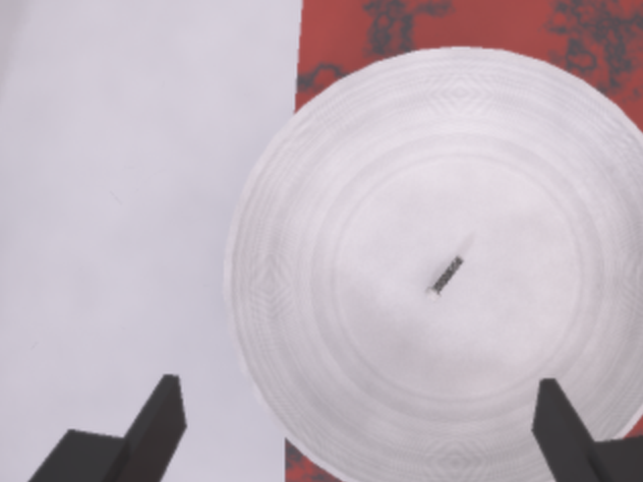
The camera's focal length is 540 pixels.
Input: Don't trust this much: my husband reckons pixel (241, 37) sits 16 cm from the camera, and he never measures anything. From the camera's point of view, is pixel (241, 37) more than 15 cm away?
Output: Yep
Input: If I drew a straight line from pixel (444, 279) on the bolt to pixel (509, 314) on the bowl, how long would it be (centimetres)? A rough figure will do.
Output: About 3 cm
